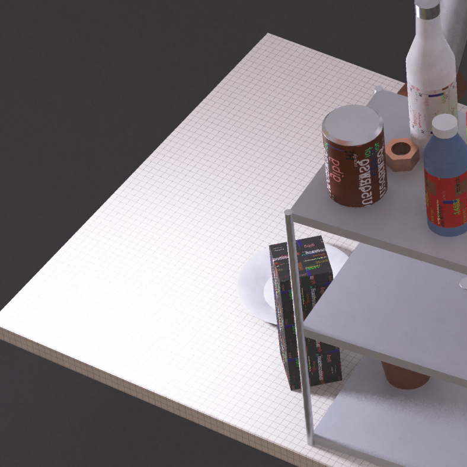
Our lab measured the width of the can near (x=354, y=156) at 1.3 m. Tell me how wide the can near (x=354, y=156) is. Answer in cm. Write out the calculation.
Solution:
1.3 m can't be right, so I'll go by the picture.
Depth: about 410.2 cm
Opposite edges: (324, 158), (385, 153)
Size in the image = sqrt((385 - 324)^2 + (158 - 153)^2) = 61 px
Focal length: about 3410 px
Actual size = depth * size in the image / focal length = 410.2 * 61 / 3410 = 7.3 cm
